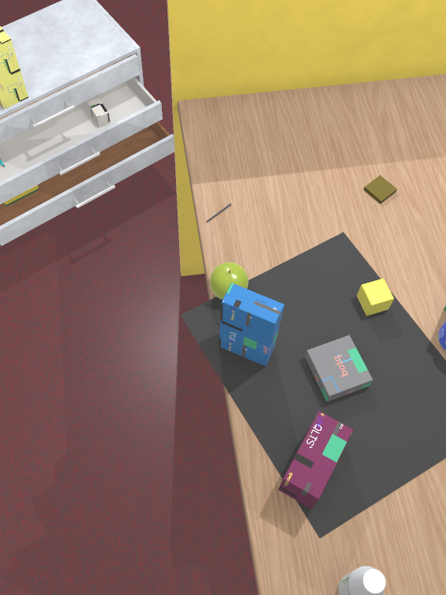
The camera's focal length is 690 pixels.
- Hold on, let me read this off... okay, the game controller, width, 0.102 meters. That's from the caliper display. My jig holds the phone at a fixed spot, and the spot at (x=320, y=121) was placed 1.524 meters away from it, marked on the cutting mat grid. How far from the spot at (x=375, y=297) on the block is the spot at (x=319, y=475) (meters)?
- 0.362 meters.
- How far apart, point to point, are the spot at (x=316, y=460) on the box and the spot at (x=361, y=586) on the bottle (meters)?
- 0.199 meters.
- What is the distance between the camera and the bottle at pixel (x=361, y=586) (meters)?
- 0.963 meters.
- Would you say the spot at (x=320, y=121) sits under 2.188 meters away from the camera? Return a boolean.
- True
